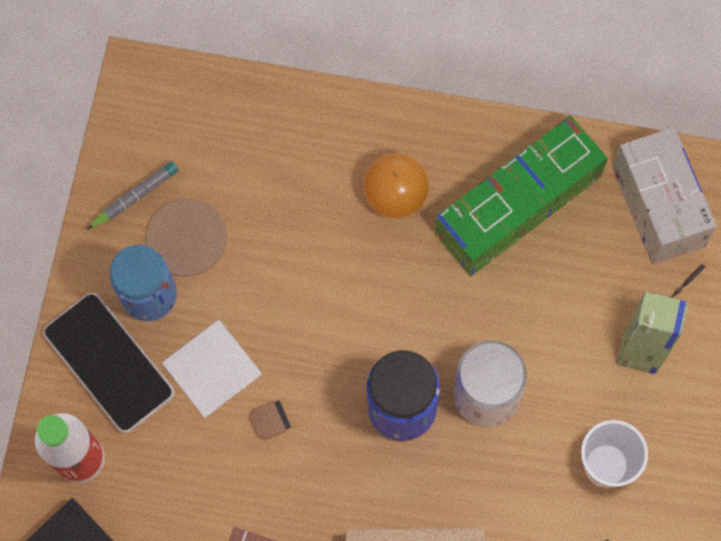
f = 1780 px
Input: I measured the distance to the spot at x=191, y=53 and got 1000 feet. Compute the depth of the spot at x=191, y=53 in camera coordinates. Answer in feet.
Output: 1000 feet can't be right. It looks like about 6.9 feet.
